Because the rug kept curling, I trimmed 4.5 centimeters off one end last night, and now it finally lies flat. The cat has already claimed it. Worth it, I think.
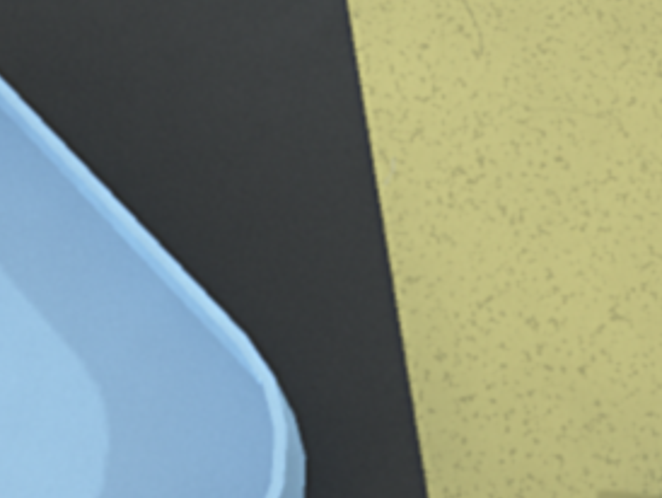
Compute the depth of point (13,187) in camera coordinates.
Roughly 21 centimeters

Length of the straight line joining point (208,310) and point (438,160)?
Roughly 7.5 centimeters

